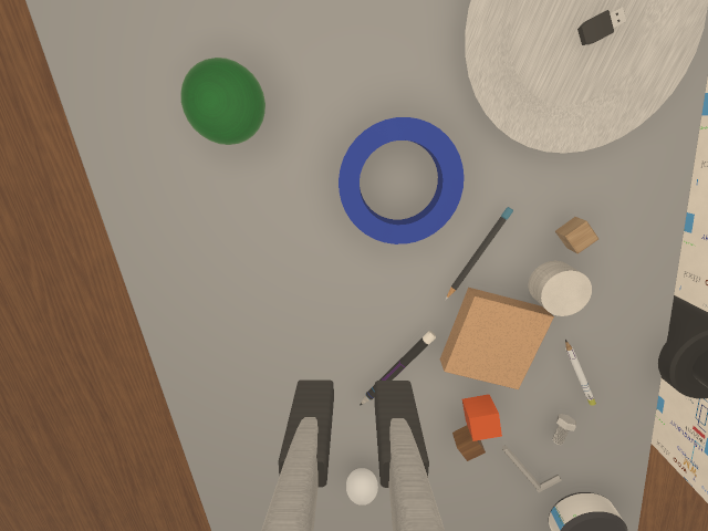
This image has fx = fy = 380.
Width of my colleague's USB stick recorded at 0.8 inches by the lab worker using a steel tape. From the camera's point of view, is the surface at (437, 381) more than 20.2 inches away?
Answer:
No
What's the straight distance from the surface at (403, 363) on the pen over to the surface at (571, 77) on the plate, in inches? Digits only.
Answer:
12.5
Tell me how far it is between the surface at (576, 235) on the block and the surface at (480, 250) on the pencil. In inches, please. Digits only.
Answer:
3.4
